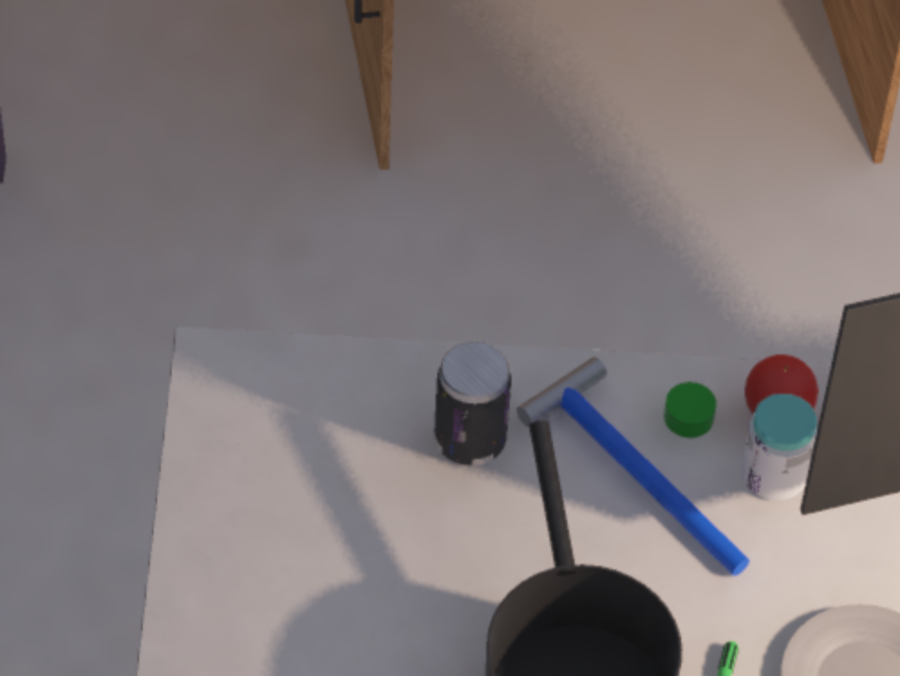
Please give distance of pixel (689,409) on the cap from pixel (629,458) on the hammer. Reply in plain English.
The distance is about 0.1 meters.
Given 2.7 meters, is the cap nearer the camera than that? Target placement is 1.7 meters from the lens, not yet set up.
No
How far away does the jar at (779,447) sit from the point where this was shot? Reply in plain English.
The depth is 3.5 meters.
